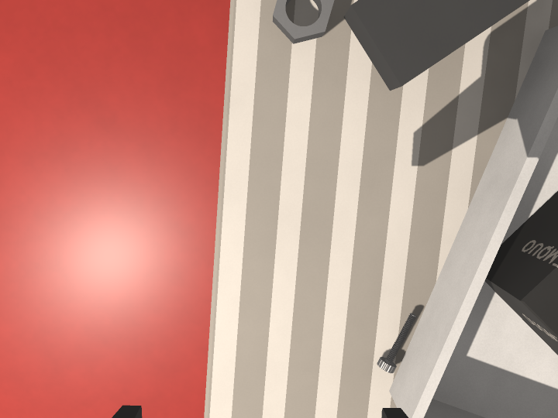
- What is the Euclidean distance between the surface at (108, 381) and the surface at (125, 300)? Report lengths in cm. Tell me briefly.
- Around 18.3 cm, point to point.
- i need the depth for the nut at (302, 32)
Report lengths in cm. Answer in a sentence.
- The nut at (302, 32) sits about 24.8 cm away.
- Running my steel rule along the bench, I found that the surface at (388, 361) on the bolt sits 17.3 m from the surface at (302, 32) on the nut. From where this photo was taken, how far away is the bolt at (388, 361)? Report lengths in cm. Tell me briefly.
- 27.9 cm from the camera.
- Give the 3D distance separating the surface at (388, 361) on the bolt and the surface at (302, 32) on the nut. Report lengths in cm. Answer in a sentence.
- That 17.3 m doesn't fit this picture. I'd estimate 17.3 cm.
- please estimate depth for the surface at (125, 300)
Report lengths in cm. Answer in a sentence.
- The surface at (125, 300) sits about 110.2 cm away.
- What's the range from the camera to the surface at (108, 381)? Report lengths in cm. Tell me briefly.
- Estimated at 112.5 cm.
